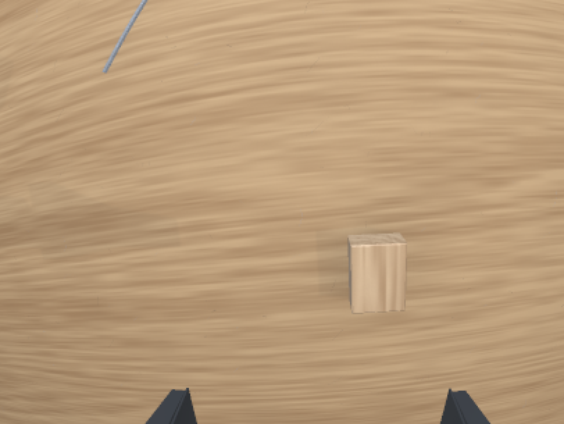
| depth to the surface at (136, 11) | 0.216 m |
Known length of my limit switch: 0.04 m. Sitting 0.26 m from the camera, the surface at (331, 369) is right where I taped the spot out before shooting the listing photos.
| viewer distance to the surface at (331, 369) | 0.26 m |
